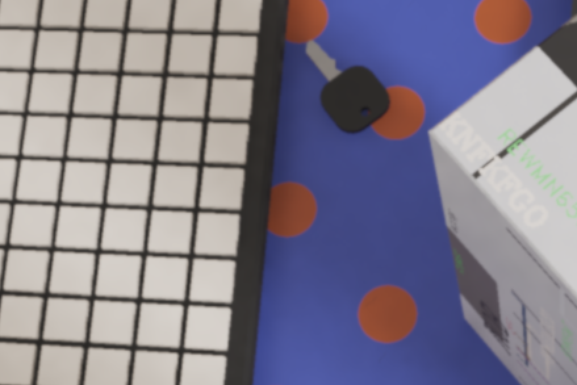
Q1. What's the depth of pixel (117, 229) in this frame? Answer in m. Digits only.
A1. 0.706

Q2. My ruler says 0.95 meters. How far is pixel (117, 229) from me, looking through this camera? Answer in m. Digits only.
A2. 0.95

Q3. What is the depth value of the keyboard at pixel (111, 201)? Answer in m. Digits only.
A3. 0.955

